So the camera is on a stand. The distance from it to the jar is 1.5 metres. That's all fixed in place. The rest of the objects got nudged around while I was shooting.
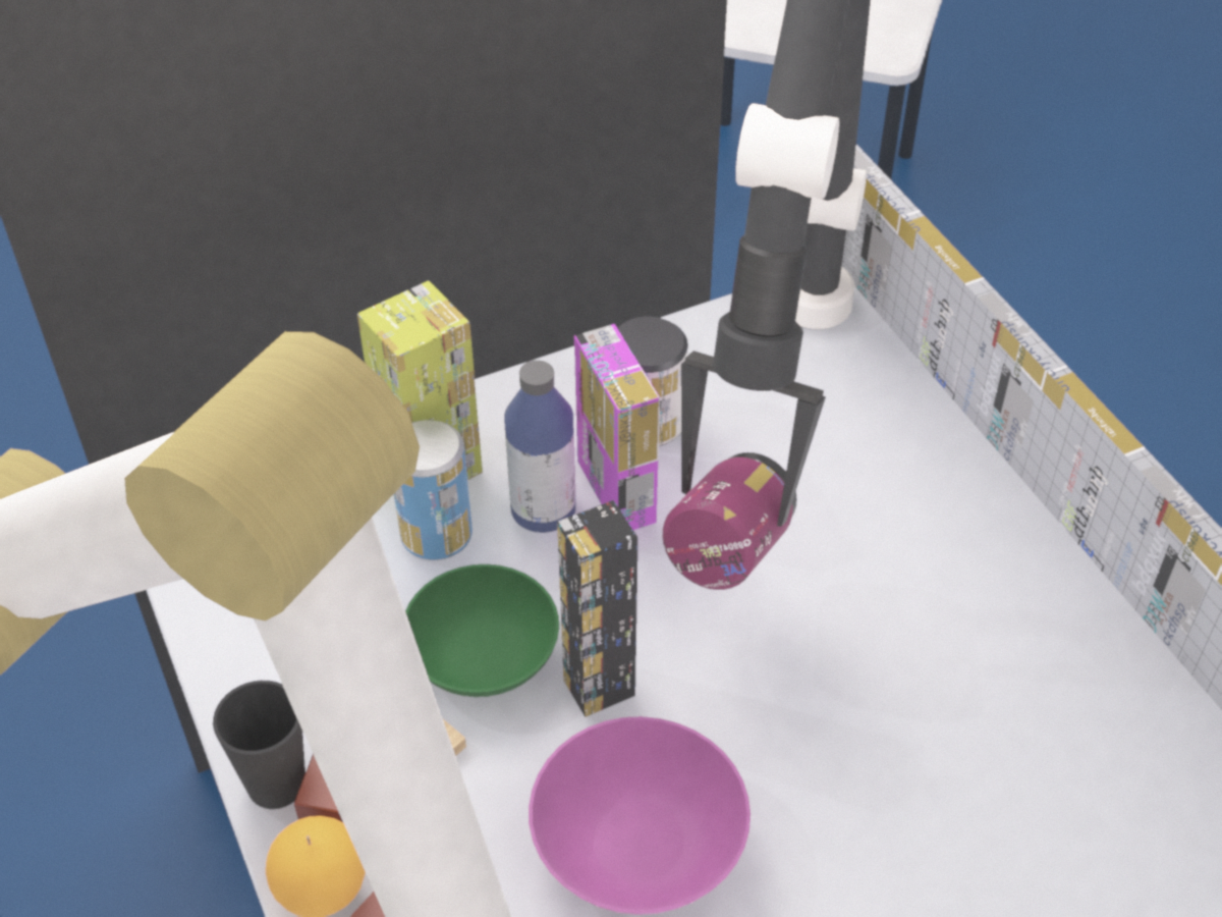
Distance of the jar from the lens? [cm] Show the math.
Distance from the camera ≈ 150.0 cm, as given
So the depth is 150.0 cm.
